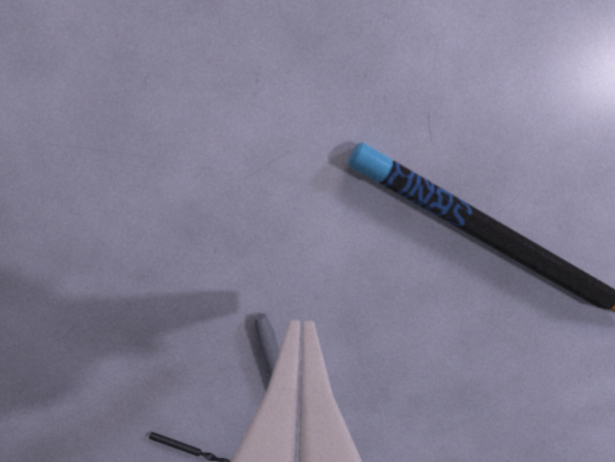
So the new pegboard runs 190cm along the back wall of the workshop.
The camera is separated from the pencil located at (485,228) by 15.2cm.
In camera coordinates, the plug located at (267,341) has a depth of 17.1cm.
